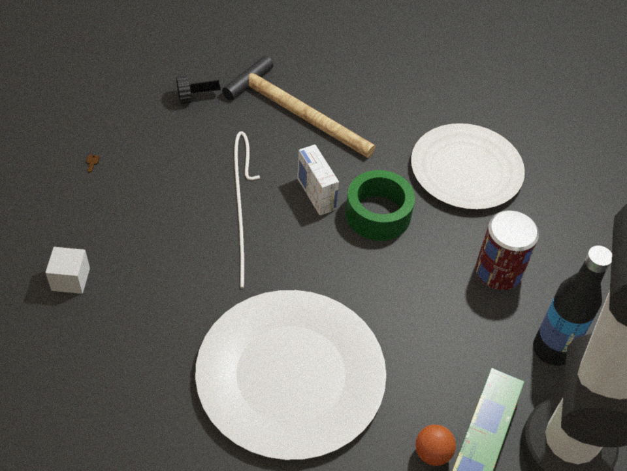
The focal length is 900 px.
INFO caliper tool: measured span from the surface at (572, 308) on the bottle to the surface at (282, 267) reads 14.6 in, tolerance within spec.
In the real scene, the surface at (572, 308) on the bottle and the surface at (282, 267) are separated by 14.6 in, point to point.
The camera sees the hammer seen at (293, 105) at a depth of 52.4 in.
